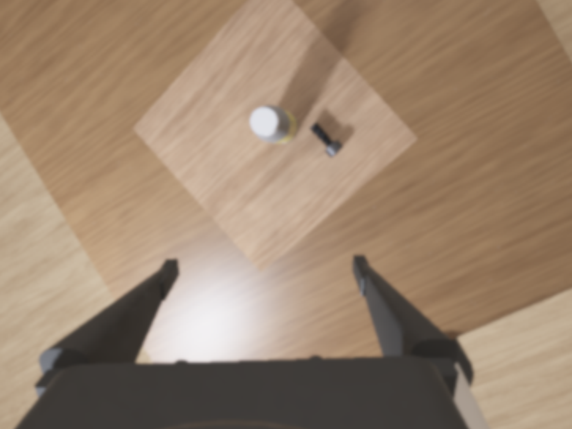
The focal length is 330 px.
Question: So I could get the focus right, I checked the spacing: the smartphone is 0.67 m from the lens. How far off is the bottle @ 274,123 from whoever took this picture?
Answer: Estimated at 0.356 m.

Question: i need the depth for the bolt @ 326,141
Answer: The camera is 0.443 m from the bolt @ 326,141.

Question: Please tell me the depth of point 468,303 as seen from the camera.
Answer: That's 0.468 m.

